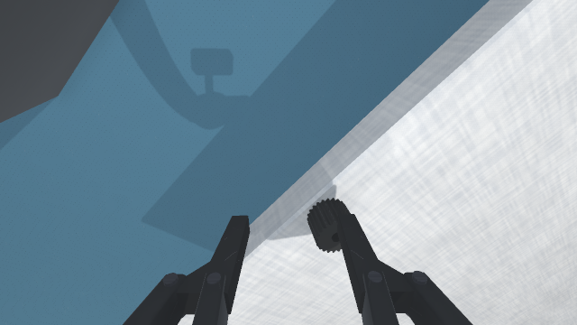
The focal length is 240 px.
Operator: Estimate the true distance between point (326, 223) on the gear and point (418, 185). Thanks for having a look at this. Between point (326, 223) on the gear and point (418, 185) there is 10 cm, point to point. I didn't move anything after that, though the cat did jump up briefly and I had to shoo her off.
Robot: Measured point to point, point (326, 223) on the gear and point (418, 185) are 10 cm apart.
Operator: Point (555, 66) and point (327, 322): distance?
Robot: Going straight from point (555, 66) to point (327, 322) covers 34.7 cm.
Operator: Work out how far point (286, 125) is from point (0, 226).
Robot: The 3D distance between point (286, 125) and point (0, 226) comes to 127.5 cm.
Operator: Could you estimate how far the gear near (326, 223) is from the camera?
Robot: The camera sees the gear near (326, 223) at a depth of 18.2 cm.
